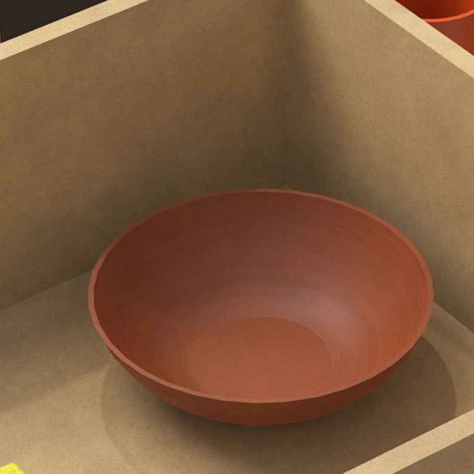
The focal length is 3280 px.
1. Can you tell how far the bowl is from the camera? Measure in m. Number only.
1.84
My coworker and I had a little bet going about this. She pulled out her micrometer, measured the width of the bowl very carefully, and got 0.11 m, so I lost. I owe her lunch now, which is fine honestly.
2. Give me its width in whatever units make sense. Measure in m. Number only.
0.11
